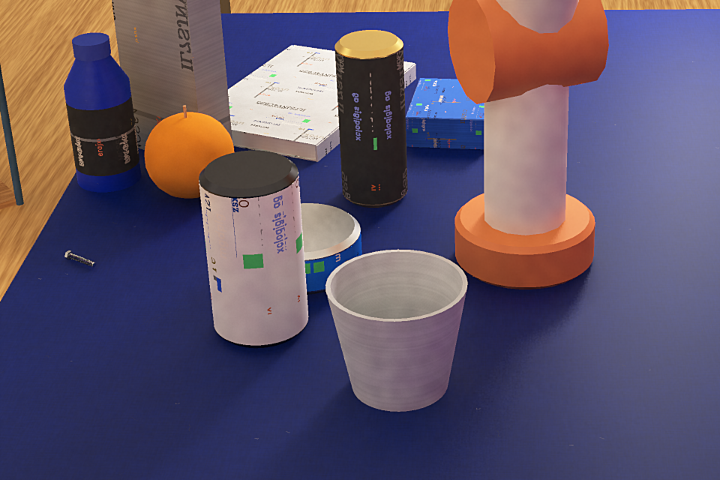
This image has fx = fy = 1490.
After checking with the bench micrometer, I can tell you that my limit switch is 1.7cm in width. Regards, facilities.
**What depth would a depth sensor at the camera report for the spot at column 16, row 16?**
approx. 370cm

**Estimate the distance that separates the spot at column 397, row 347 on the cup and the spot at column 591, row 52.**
approx. 25.3cm

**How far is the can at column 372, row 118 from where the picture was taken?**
approx. 114.9cm

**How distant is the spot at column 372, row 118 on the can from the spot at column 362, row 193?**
approx. 6.7cm

